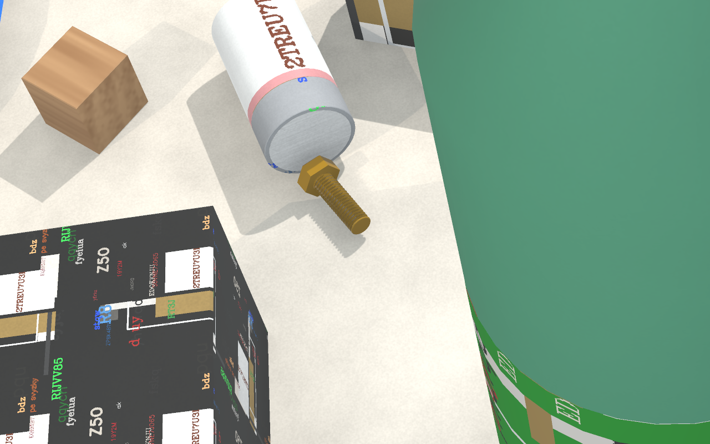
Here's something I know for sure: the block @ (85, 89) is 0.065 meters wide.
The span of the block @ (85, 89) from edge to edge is 0.065 meters.
